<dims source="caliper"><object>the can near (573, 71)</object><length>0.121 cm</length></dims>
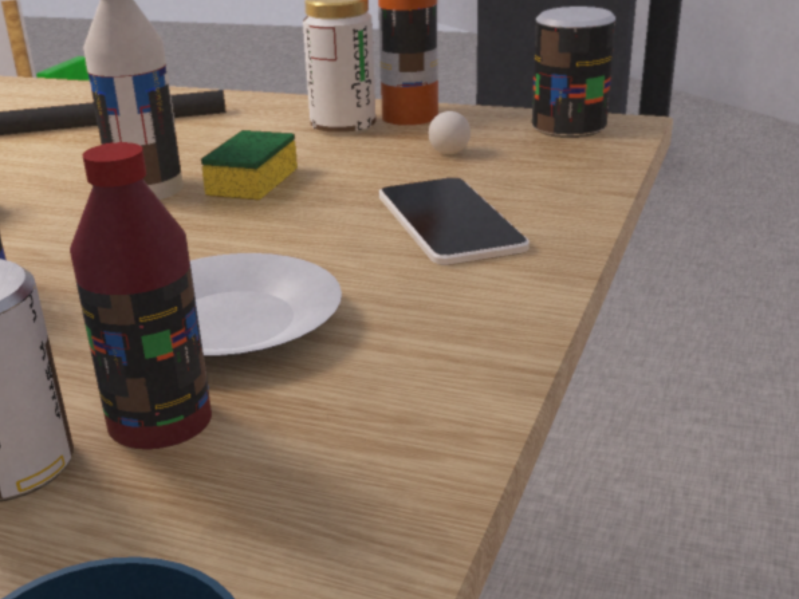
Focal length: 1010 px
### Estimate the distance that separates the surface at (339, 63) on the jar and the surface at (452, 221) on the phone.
About 0.278 m.

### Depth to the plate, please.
About 0.71 m.

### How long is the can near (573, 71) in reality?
I think there's been a mix-up: it looks like 0.121 m, not 0.121 cm.

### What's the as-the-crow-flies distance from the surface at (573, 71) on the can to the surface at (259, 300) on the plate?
About 0.437 m.

